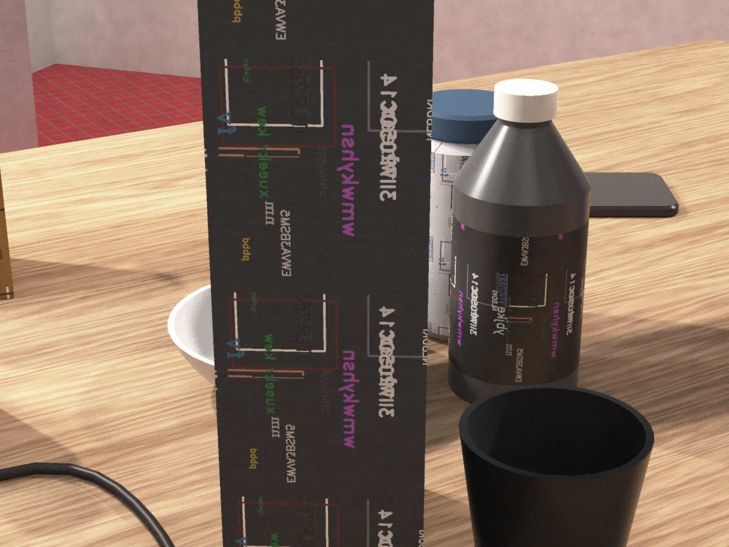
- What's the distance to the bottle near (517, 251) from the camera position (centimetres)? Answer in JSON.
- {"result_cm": 64.4}
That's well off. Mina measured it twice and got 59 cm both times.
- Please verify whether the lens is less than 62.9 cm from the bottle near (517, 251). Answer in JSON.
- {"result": true}
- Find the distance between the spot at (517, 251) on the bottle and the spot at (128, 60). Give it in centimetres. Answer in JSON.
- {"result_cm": 407.7}
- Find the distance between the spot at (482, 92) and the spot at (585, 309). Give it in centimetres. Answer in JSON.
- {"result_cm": 13.2}
